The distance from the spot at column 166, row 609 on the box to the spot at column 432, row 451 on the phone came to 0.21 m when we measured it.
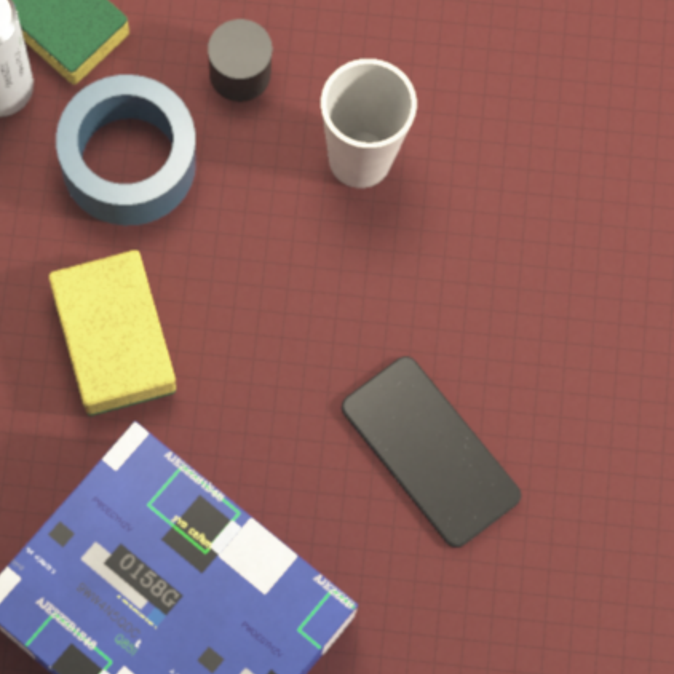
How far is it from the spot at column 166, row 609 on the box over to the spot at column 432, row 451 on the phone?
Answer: 0.21 m
